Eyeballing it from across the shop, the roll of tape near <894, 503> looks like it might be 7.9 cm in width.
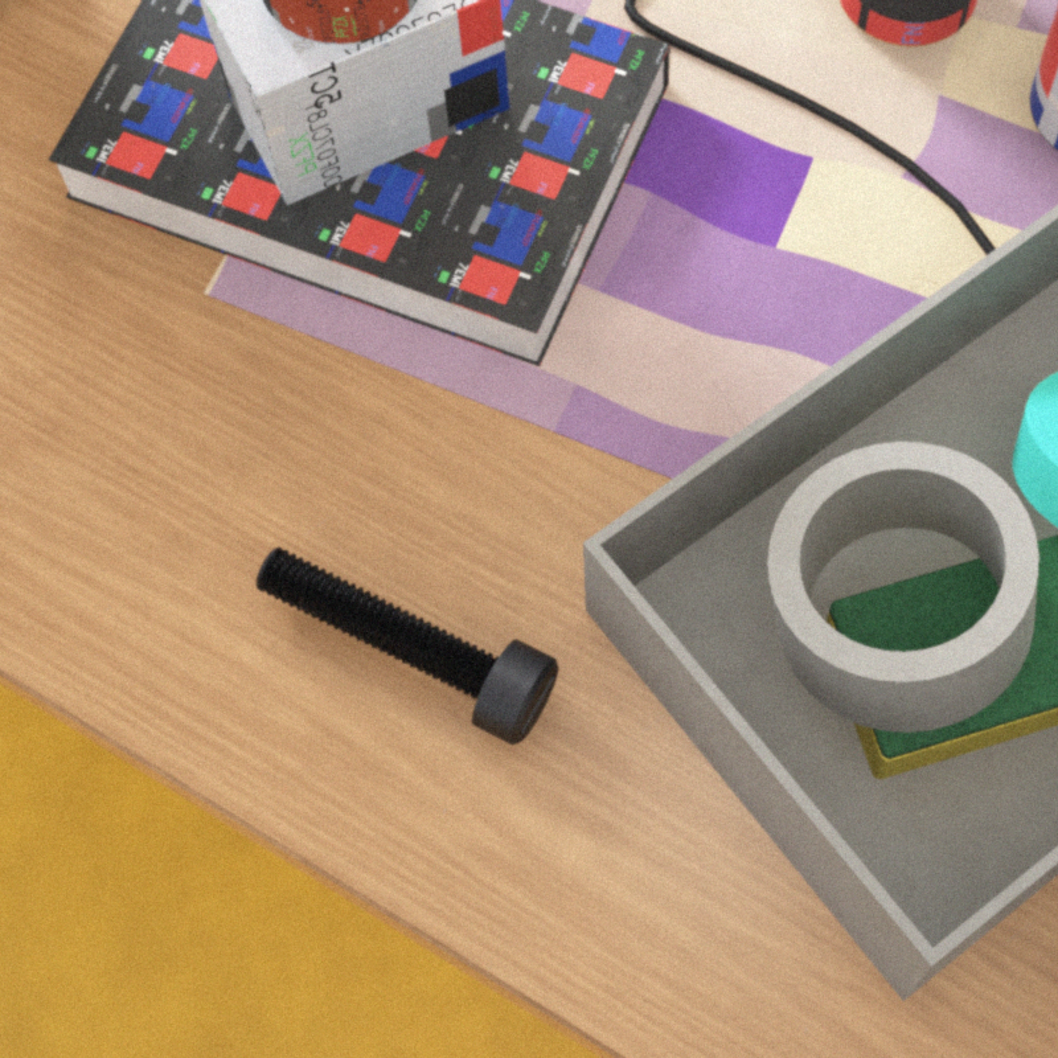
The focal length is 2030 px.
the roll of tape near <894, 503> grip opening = 9.6 cm.
